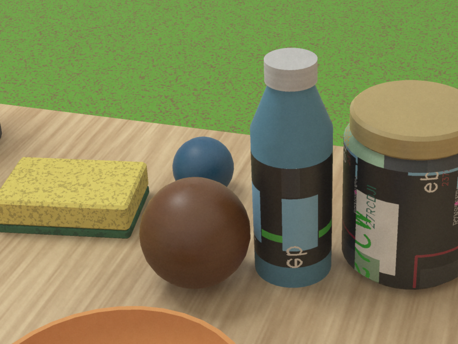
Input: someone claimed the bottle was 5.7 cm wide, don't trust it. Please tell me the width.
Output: 4.7 cm
